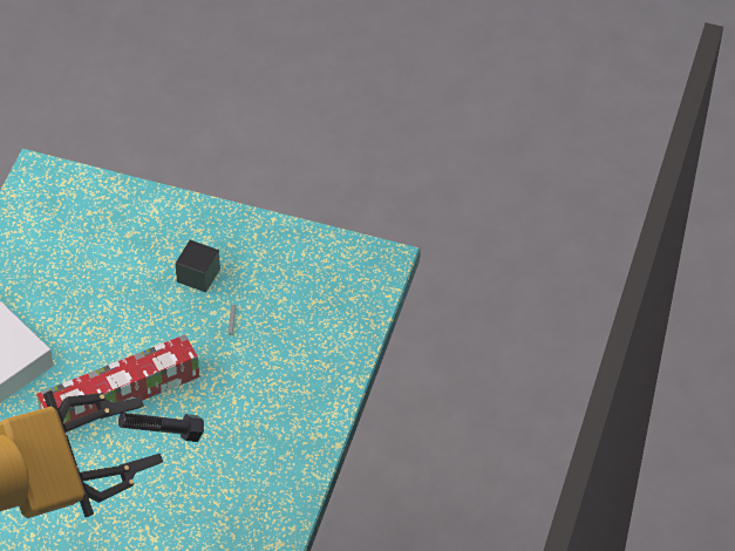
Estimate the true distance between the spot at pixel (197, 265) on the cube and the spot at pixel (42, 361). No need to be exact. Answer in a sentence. As the crow flies, the spot at pixel (197, 265) on the cube to the spot at pixel (42, 361) is 0.2 m.
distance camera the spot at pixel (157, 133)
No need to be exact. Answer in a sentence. The distance from the camera to the spot at pixel (157, 133) is 4.3 m.
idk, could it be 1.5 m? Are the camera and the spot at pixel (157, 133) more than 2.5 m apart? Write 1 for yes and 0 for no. 1
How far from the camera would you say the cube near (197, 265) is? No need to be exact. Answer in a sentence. Along the camera's viewing axis, the cube near (197, 265) is 2.8 m out.
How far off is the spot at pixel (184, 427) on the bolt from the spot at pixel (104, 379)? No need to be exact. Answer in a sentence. The spot at pixel (184, 427) on the bolt and the spot at pixel (104, 379) are 0.3 m apart.
